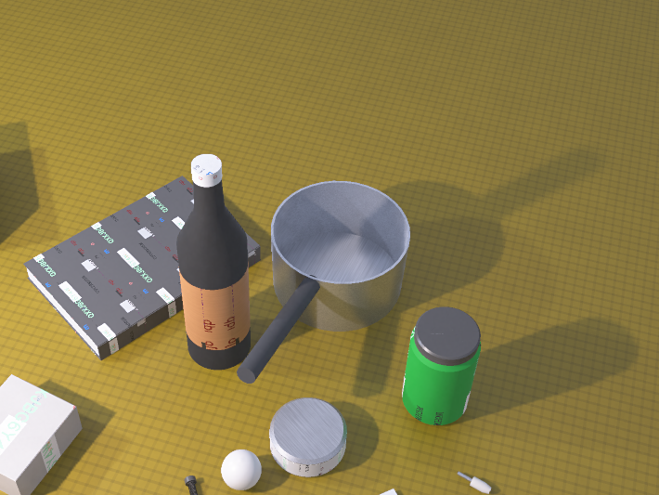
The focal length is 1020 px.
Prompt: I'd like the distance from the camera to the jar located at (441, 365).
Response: 108.3 centimeters, roughly.

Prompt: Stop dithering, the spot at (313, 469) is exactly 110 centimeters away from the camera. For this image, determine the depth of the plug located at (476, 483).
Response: 110.7 centimeters.

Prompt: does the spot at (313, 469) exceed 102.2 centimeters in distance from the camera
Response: Yep.

